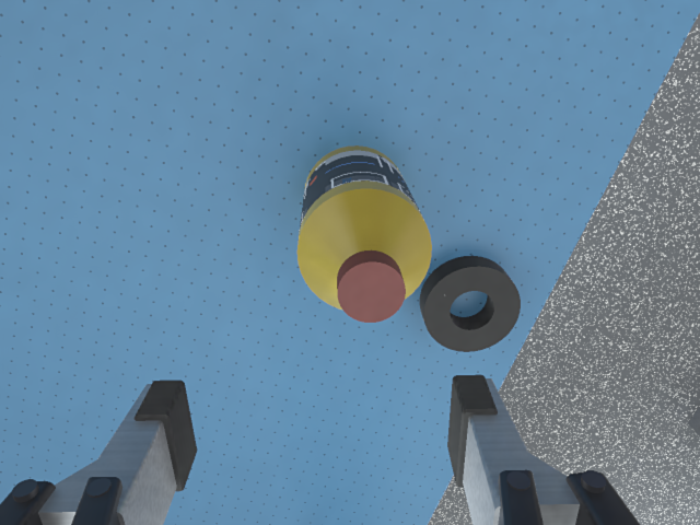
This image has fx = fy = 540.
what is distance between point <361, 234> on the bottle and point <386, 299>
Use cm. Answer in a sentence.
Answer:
My estimate is 3.3 centimeters.
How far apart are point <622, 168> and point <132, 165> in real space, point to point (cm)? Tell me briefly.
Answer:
Somewhere around 105 centimeters.
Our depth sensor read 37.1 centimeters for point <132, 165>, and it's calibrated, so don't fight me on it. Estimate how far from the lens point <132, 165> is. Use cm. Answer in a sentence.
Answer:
It's 37.1 centimeters.
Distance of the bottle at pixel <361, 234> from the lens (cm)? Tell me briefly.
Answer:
Depth: 26.3 centimeters.
